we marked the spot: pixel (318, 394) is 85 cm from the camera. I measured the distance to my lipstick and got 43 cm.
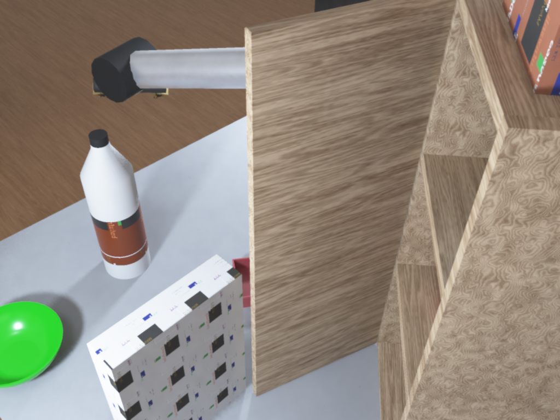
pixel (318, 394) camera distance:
85 cm
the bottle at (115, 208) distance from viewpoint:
89 cm
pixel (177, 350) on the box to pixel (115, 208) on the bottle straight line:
31 cm
